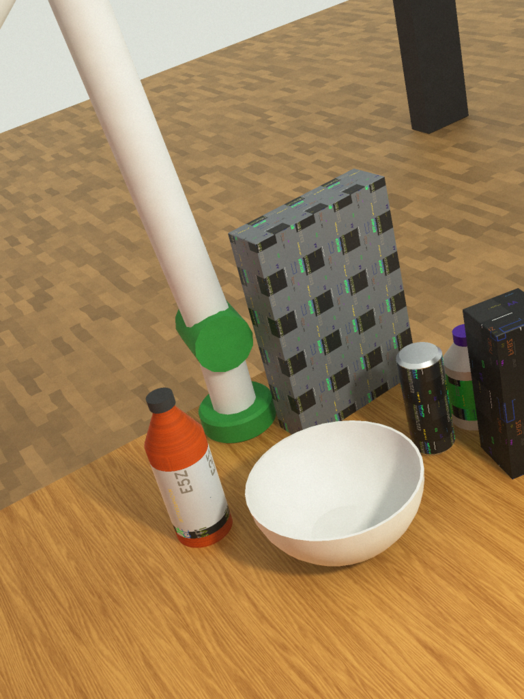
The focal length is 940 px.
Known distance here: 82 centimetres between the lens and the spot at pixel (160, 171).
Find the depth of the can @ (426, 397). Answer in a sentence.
The camera is 83.6 centimetres from the can @ (426, 397).

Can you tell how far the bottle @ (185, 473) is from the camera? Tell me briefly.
79.7 centimetres from the camera.

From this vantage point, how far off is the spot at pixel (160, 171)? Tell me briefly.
82 centimetres, as you mentioned.

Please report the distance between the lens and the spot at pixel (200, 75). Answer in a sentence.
The depth is 410.4 centimetres.

